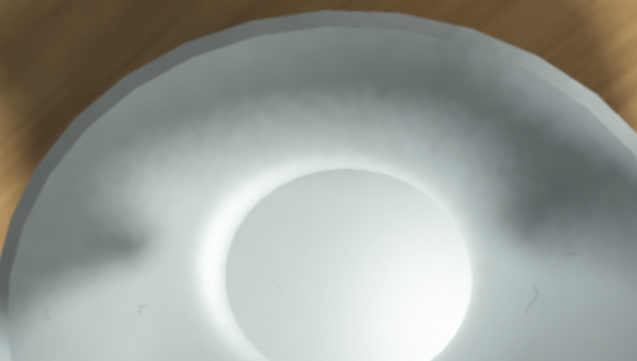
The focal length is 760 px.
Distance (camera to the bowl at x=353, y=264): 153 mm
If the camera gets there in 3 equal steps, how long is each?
51 mm
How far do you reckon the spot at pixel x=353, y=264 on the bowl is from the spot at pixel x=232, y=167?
32 mm
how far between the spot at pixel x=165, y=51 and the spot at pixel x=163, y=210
30 mm
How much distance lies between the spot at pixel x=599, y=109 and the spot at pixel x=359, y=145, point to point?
48 mm
